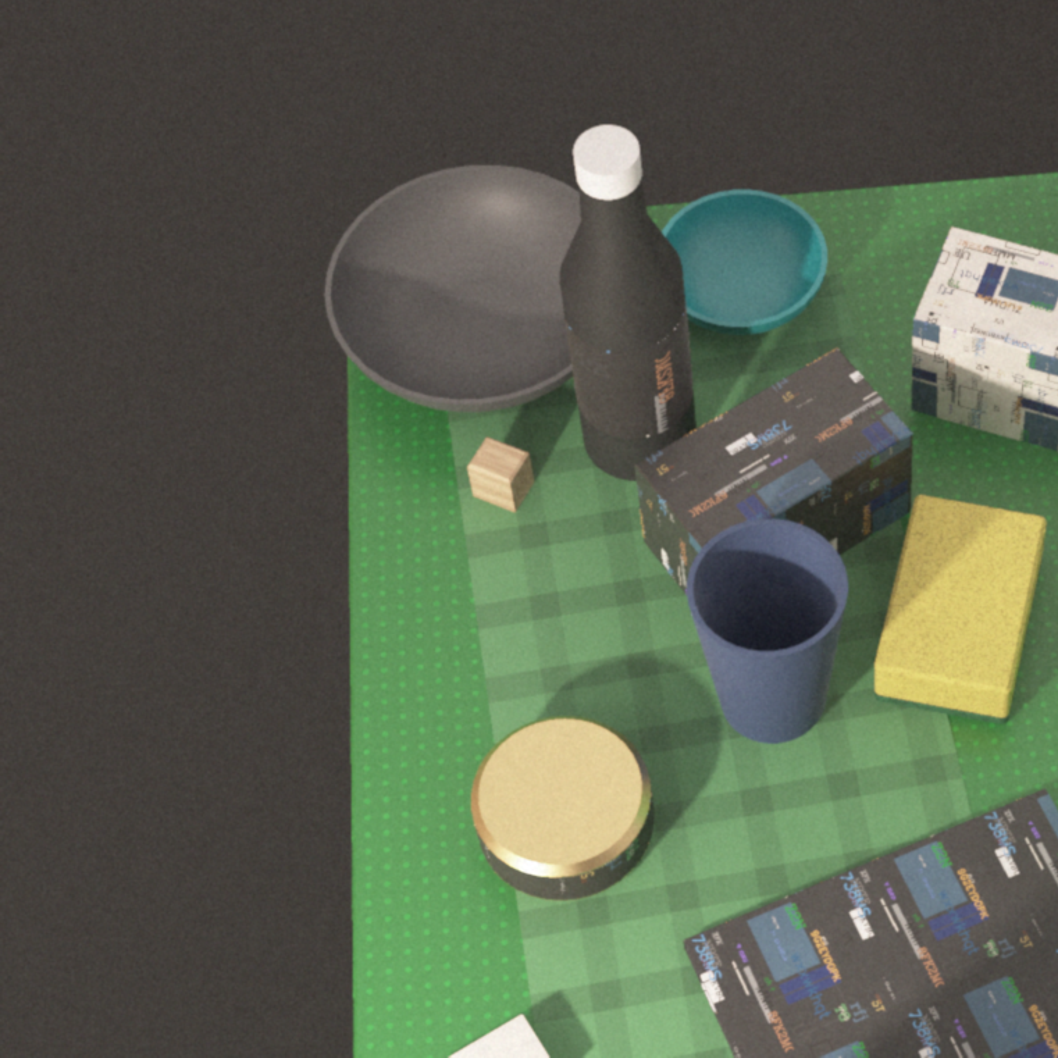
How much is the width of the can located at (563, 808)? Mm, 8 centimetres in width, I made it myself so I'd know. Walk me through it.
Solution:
Real span ≈ 8.0 cm (from the question)
No estimate is needed, so the answer is 8.0 cm.
